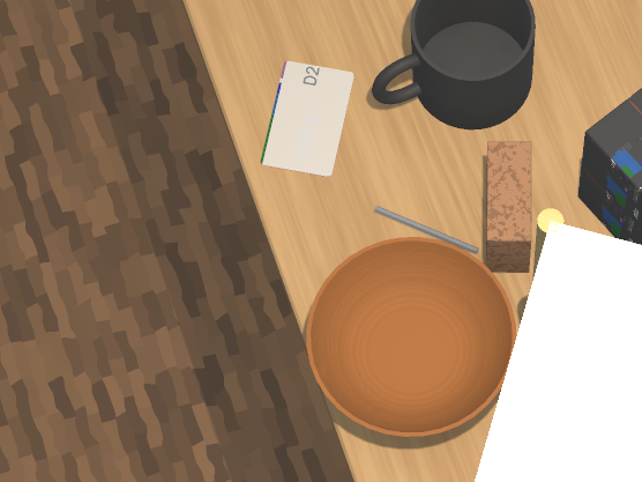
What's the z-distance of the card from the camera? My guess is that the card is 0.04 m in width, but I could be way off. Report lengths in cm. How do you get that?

True size ≈ 5.3 cm
Edges: (273, 110), (341, 126)
Apparent size = √((341 - 273)² + (126 - 110)²) = 70 px
Focal length ≈ 2500 px
Distance = focal length × true size / apparent size = 2500 × 5.3 / 70 = 189.3 cm
